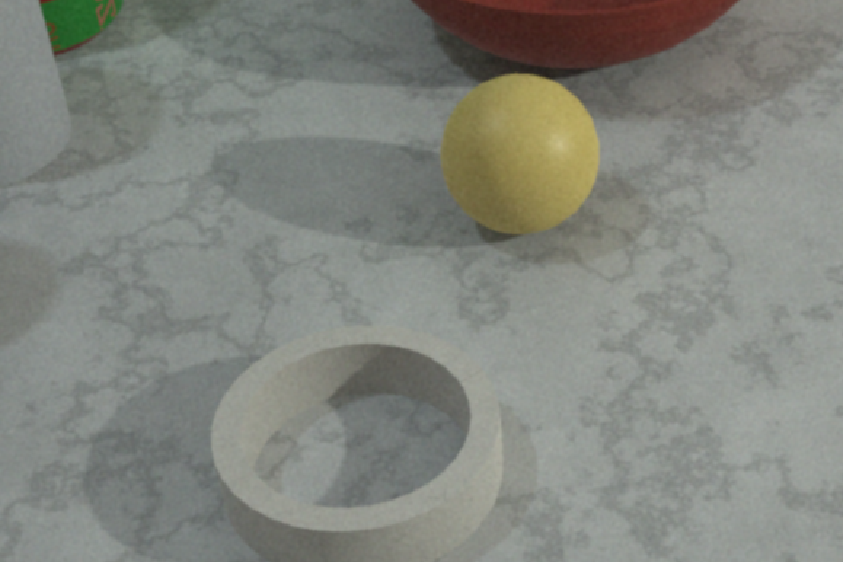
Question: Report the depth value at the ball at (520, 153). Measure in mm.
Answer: About 584 mm.

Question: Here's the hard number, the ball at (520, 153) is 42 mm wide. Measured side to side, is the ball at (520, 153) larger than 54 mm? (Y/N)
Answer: N

